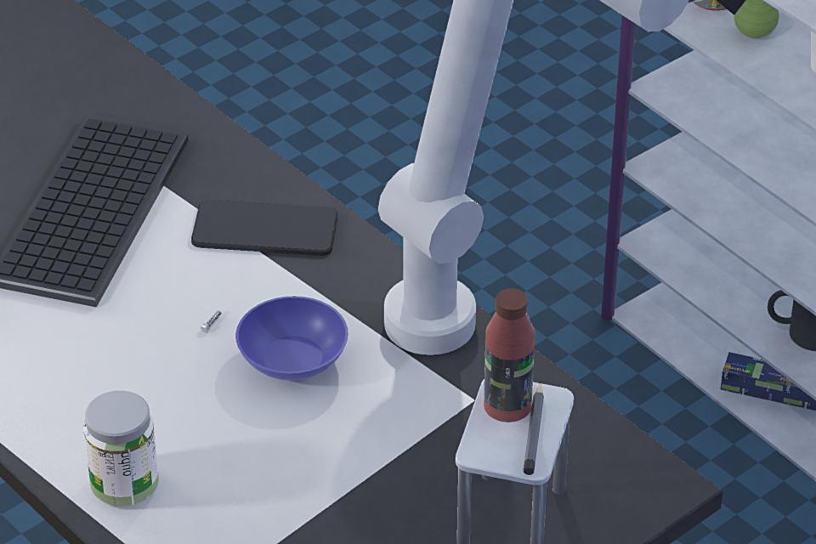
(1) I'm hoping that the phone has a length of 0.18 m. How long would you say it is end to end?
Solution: 0.16 m
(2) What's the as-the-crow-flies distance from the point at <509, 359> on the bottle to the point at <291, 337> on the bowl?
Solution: 0.4 m
